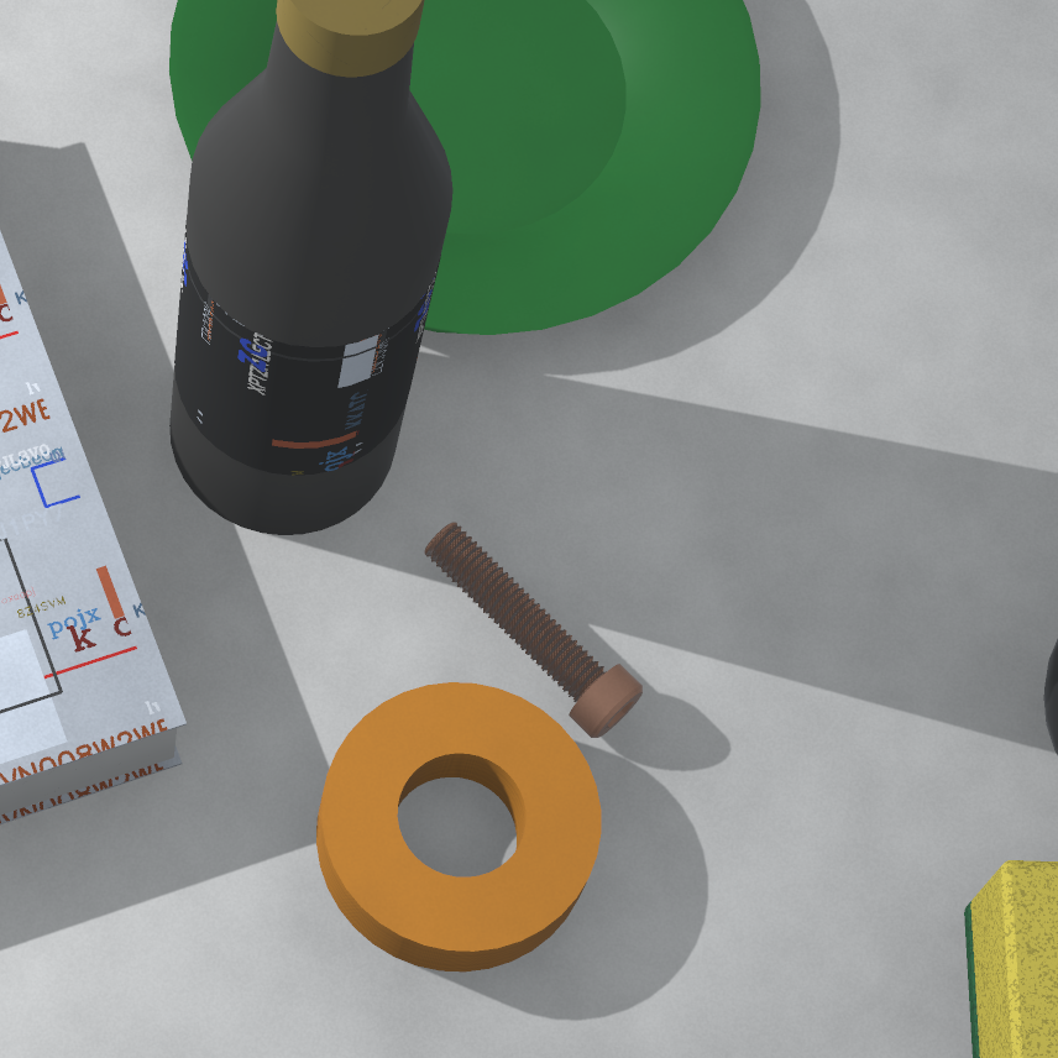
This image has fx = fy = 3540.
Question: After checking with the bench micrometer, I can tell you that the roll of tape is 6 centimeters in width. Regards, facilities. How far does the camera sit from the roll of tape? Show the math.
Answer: True span = 6.0 cm (as stated)
Edges: (326, 776), (588, 877)
Apparent span = √((588 − 326)² + (877 − 776)²) = 281 px
Depth = focal length × true span / apparent span = 3540 × 6.0 / 281 = 75.6 cm
